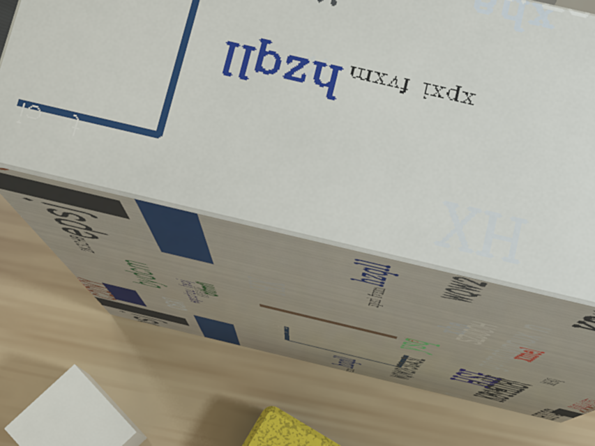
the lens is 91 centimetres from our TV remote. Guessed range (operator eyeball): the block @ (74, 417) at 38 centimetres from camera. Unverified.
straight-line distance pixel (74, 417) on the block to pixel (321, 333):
10 centimetres
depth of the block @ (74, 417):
43 centimetres
